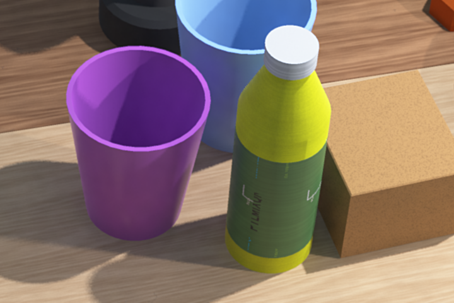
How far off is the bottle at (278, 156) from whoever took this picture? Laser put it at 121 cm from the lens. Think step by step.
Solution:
Distance = 121.0 cm, as given
No estimate is needed, so the answer is 121.0 cm.
